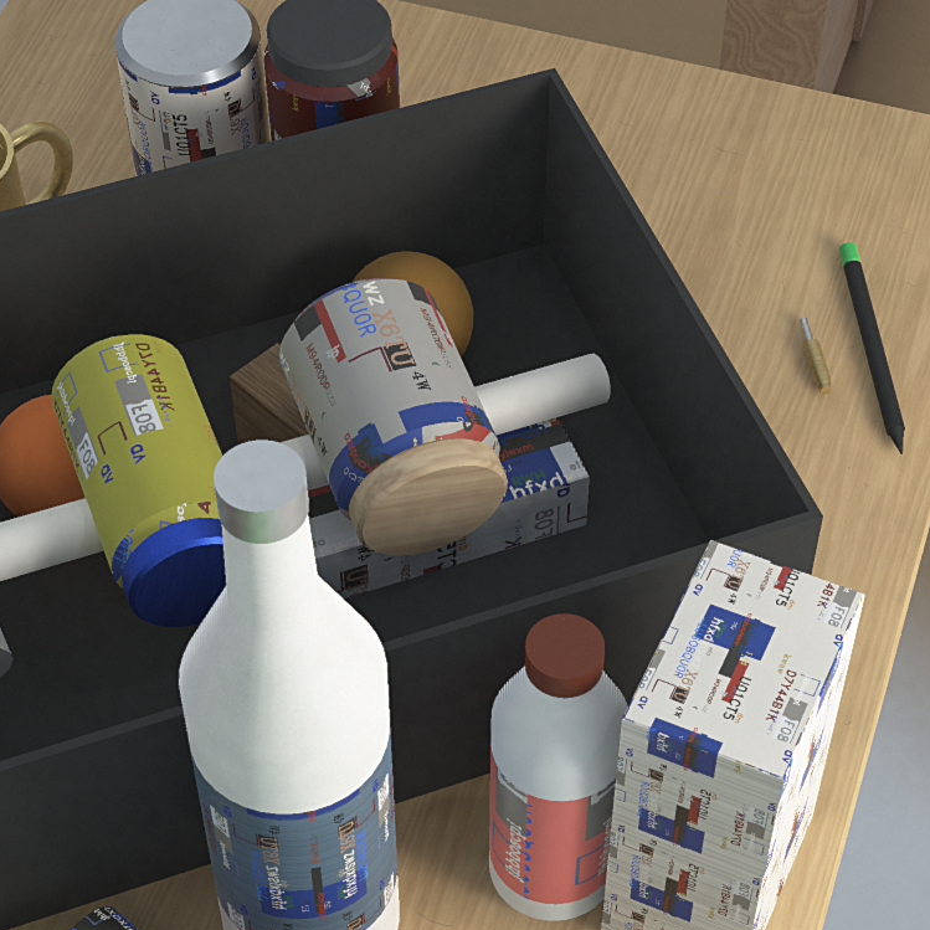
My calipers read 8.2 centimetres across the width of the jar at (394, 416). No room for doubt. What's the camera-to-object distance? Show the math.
Physical size ≈ 8.2 cm (as stated)
Endpoints: (314, 448), (471, 383)
Apparent size = √((471 − 314)² + (448 − 383)²) = 170 px
Focal length ≈ 2280 px
Depth = focal length × physical size / apparent size = 2280 × 8.2 / 170 = 110.0 cm
